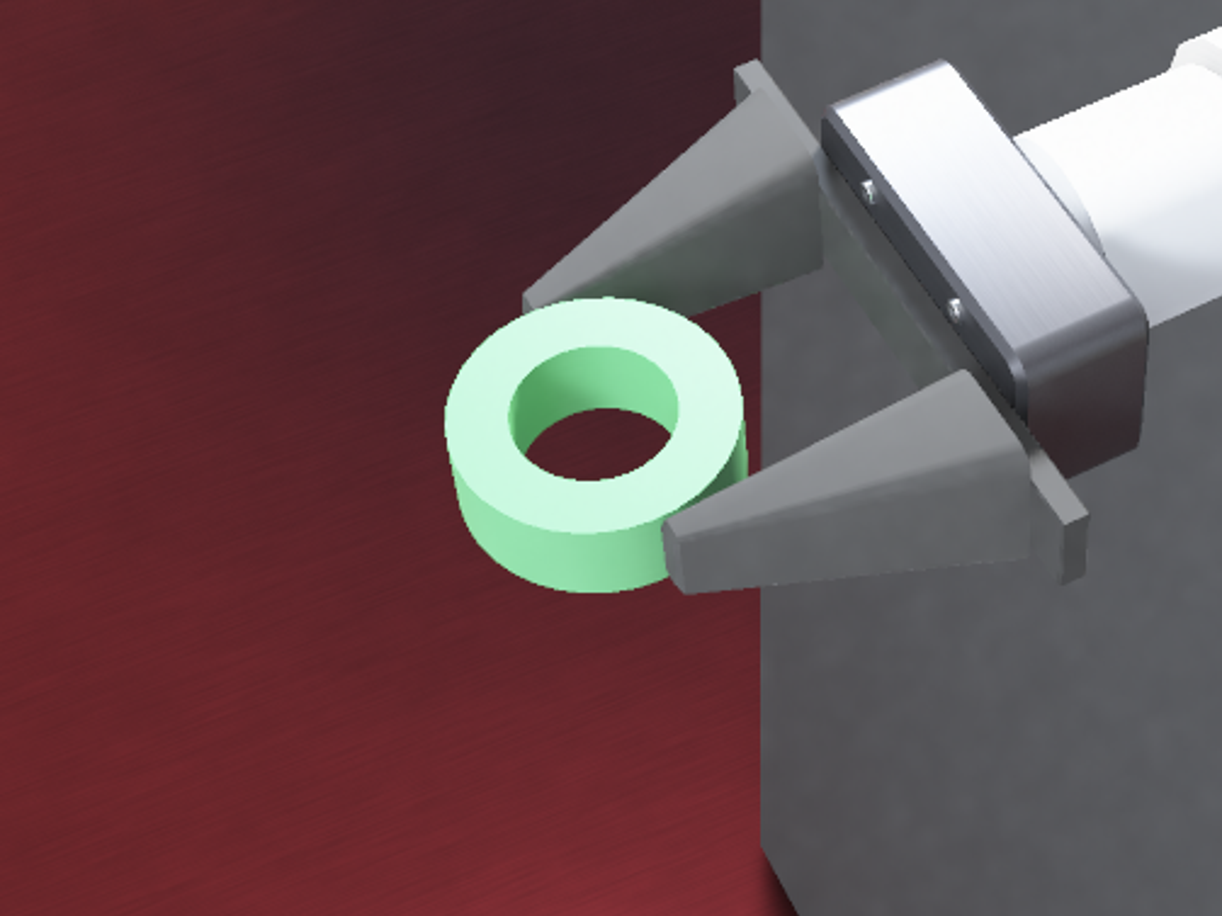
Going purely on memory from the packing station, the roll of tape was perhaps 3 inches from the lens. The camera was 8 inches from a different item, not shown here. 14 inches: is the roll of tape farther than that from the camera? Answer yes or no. Yes
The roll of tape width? Roughly 2 inches
